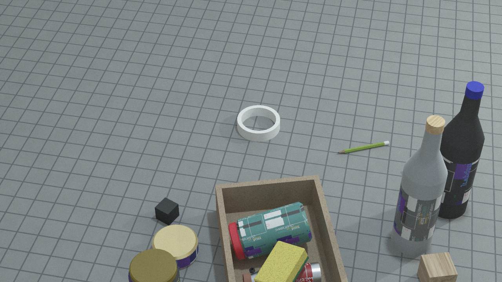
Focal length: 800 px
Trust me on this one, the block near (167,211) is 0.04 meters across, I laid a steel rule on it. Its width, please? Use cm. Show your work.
Actual size = 4.0 cm, as given
Answer: 4.0 cm
